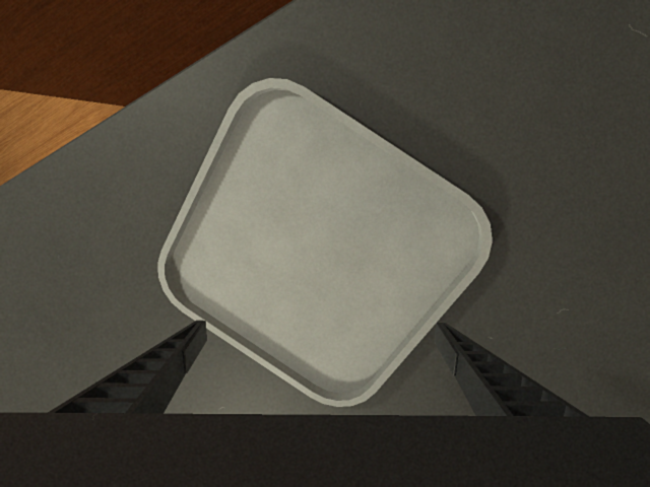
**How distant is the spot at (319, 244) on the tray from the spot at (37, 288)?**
approximately 283 millimetres

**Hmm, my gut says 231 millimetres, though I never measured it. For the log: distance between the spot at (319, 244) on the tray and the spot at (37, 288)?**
approximately 283 millimetres

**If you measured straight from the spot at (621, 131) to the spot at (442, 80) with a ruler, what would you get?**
approximately 113 millimetres

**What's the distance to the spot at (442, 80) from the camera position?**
approximately 230 millimetres

